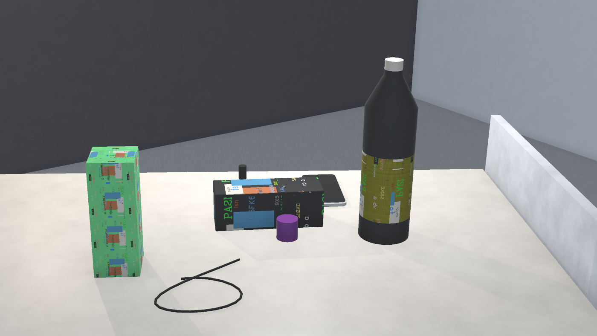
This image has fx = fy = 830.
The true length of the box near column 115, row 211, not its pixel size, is 0.7 feet.
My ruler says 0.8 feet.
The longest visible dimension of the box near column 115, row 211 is 0.8 feet.
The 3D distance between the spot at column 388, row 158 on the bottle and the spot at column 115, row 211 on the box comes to 1.8 feet.
